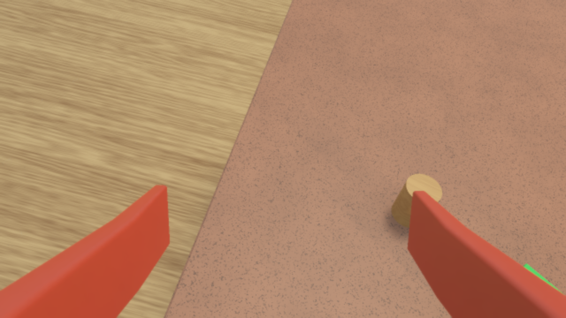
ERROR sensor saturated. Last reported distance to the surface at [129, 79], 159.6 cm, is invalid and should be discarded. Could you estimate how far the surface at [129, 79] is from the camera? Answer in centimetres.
About 144.1 cm.
